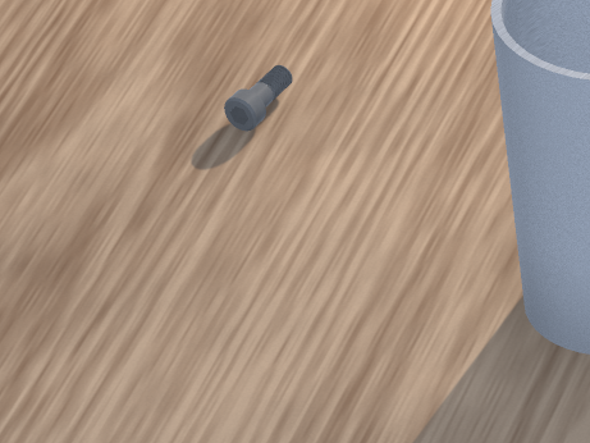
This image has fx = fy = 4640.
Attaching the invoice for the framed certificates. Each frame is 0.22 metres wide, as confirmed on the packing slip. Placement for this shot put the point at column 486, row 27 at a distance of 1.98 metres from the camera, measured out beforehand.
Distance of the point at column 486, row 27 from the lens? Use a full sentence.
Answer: The point at column 486, row 27 has a depth from the camera of 1.98 metres.
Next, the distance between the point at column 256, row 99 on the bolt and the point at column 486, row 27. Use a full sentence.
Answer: The vector from the point at column 256, row 99 on the bolt to the point at column 486, row 27 has a length of 0.12 metres.
